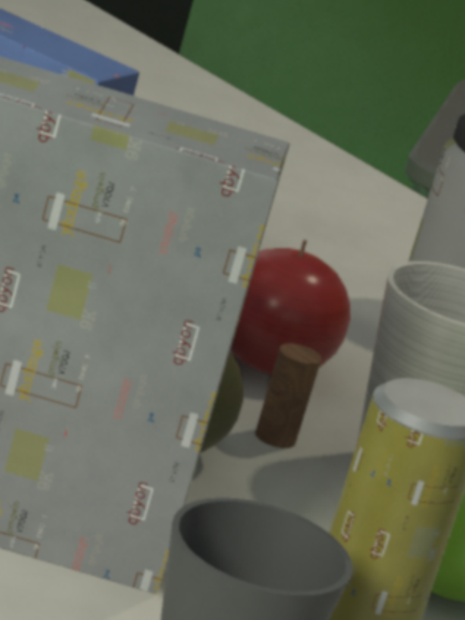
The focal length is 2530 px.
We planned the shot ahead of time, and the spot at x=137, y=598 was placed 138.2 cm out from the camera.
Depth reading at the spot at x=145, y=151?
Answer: 130.1 cm.
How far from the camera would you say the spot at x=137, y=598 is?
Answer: 138.2 cm.
